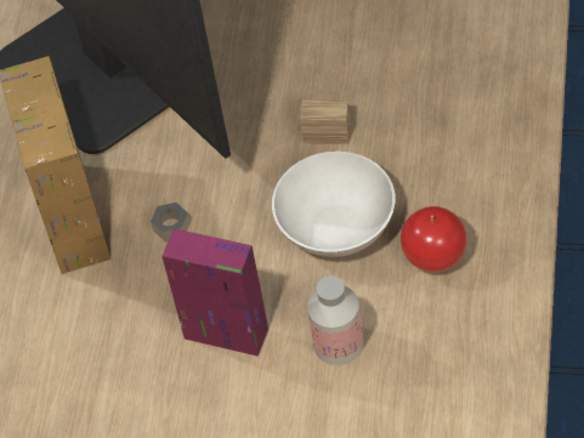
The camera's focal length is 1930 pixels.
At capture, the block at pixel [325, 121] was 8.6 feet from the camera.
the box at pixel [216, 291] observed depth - 7.8 feet
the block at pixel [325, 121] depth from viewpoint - 8.6 feet
